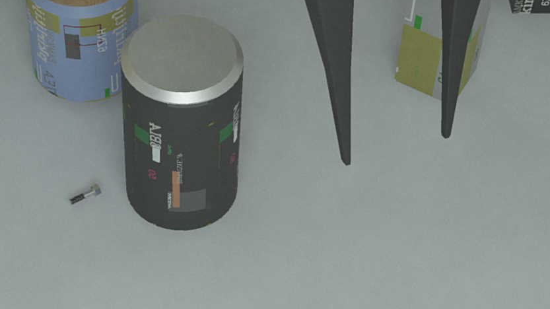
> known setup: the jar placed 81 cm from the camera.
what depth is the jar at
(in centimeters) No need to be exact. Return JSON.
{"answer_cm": 81}
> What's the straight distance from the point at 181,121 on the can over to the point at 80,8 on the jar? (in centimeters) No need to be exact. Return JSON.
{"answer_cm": 11}
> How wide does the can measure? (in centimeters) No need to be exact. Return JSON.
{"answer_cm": 6}
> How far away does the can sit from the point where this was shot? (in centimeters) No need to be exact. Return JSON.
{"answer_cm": 74}
